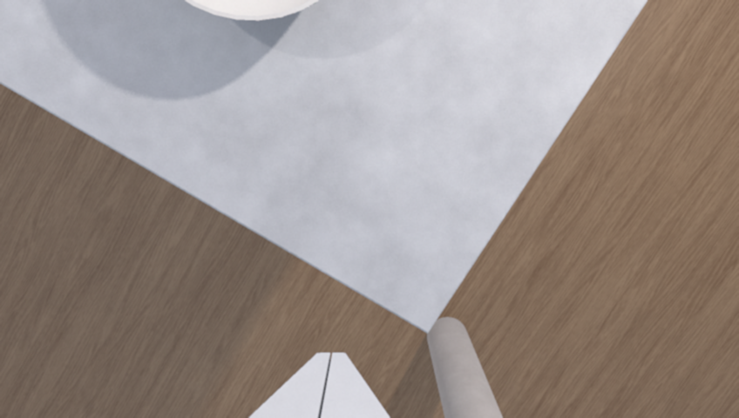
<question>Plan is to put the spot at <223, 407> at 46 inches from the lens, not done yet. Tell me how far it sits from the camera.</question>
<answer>Roughly 50.7 inches.</answer>
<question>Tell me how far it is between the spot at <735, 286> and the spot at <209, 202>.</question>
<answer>Somewhere around 47.8 inches.</answer>
